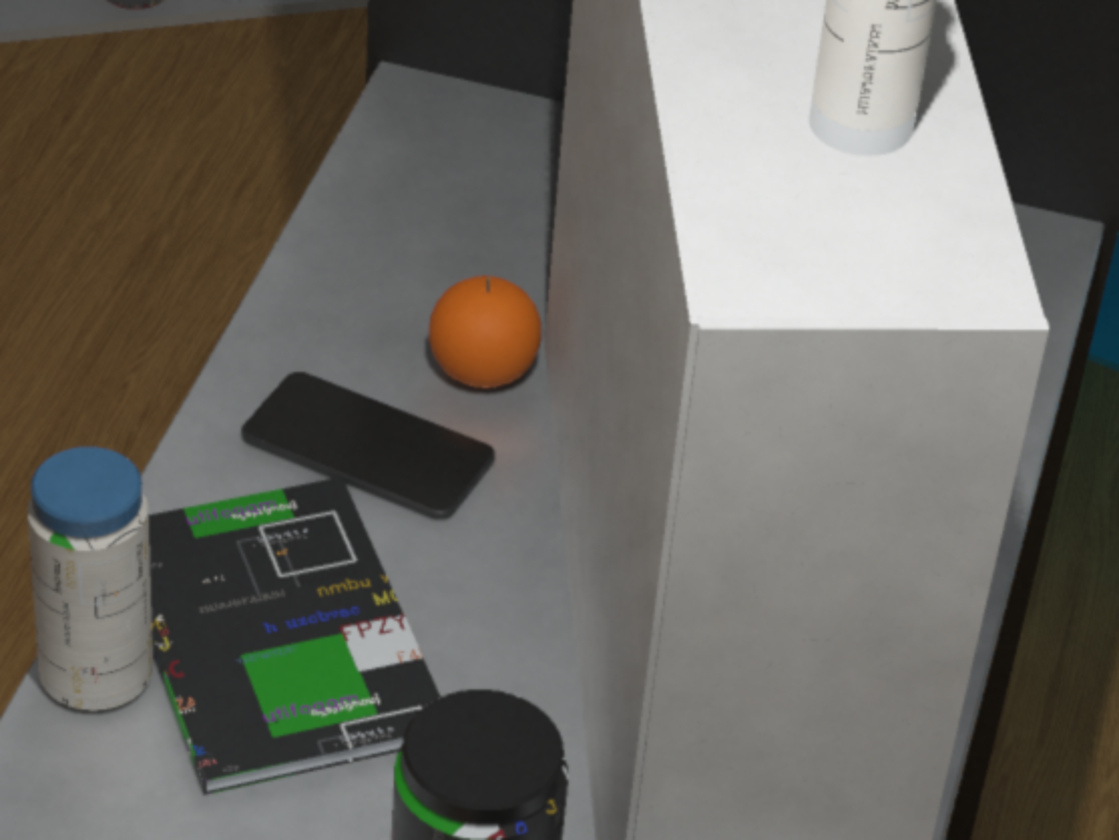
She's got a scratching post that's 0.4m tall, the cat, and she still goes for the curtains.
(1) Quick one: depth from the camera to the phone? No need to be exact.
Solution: Around 1.9m.
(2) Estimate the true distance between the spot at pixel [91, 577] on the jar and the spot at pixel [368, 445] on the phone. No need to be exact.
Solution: Around 0.3m.
